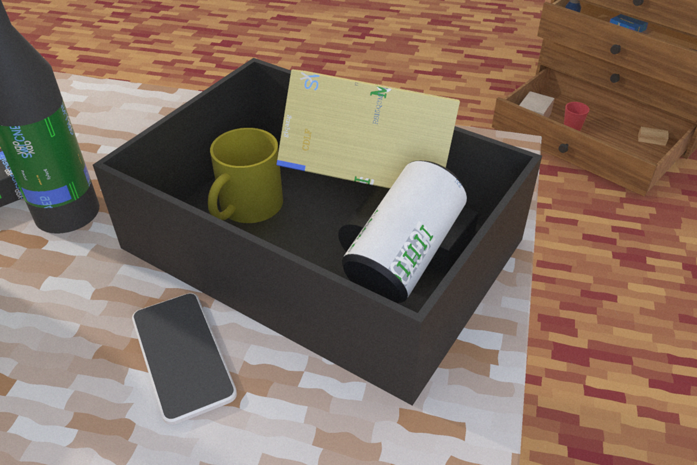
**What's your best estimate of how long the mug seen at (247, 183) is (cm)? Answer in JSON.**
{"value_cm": 11.2}

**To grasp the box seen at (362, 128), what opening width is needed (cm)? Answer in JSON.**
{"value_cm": 9.6}

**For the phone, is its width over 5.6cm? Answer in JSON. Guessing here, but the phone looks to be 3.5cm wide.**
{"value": true}

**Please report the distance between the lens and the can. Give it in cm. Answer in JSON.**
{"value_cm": 56.7}

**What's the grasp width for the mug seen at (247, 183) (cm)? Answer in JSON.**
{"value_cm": 7.4}

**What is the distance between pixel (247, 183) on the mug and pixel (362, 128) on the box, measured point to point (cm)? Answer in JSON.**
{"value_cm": 16.4}

